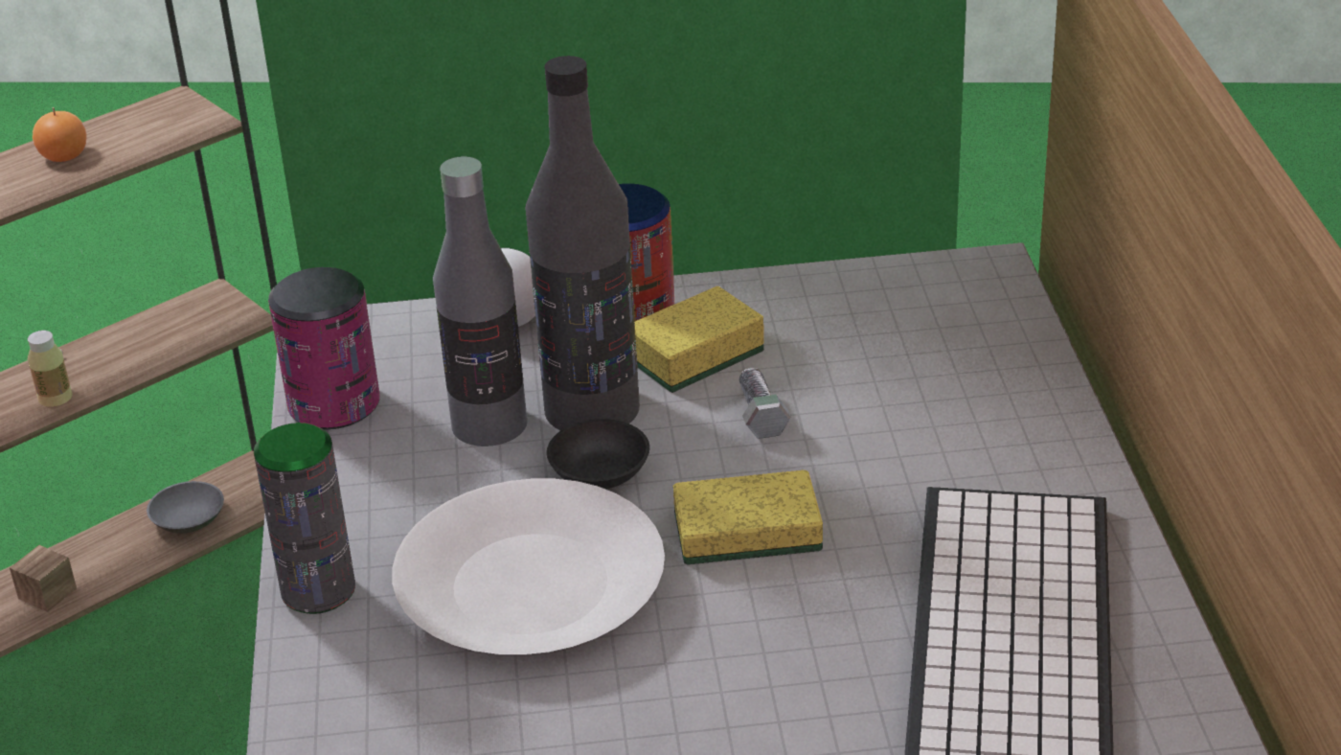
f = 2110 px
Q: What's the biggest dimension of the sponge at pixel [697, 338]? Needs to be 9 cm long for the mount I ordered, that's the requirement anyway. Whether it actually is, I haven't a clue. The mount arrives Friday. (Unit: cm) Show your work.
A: Depth ≈ 170.9 cm
Edge pixels: (637, 364), (756, 312)
Apparent size = sqrt((756 - 637)^2 + (364 - 312)^2) = 130 px
Actual size = depth * apparent size / focal length = 170.9 * 130 / 2110 = 10.5 cm
